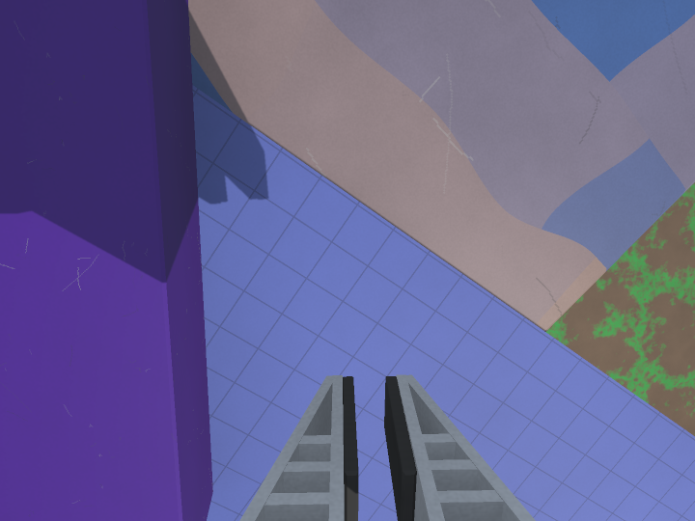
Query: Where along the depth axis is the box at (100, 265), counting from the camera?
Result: Looks like 10.8 cm.
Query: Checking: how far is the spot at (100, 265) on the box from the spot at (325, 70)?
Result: approx 9 cm
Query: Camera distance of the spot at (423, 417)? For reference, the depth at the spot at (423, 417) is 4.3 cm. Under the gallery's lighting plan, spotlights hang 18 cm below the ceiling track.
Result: 4.3 cm.
